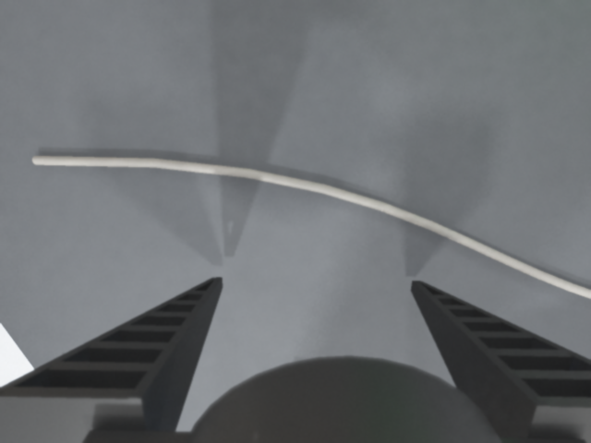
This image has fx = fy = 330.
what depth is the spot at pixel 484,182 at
0.143 m.
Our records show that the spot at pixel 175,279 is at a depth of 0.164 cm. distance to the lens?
About 0.164 m, going by the photo. Is 0.164 cm a typo?
